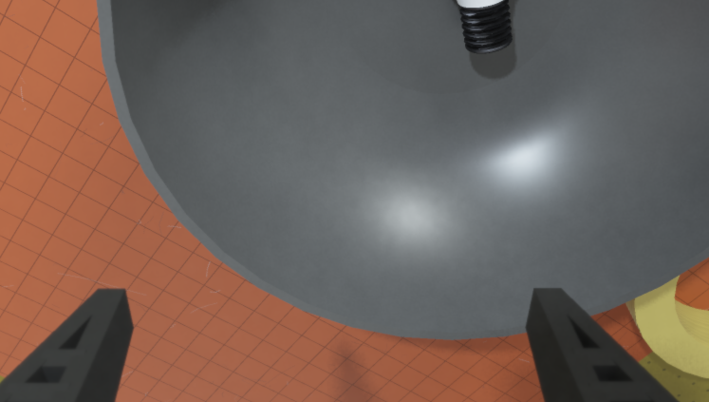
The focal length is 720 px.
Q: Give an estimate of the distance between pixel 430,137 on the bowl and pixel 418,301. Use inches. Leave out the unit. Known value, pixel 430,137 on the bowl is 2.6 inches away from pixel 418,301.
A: 2.6
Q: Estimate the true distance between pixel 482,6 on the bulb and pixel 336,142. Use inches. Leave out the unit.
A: 2.9
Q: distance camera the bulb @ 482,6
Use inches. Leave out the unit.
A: 9.3
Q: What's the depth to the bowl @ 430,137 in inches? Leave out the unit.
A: 11.2
